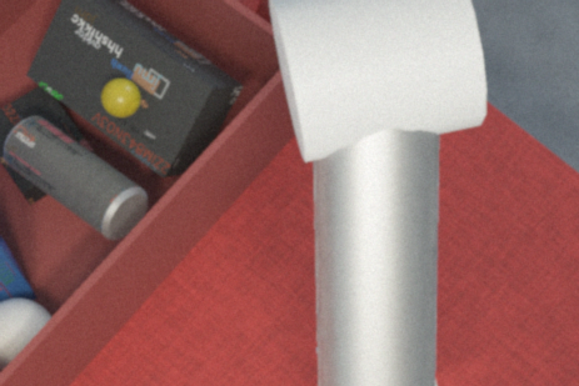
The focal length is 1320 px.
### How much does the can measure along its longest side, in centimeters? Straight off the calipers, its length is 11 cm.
11 cm

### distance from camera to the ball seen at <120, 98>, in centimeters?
91.3 cm

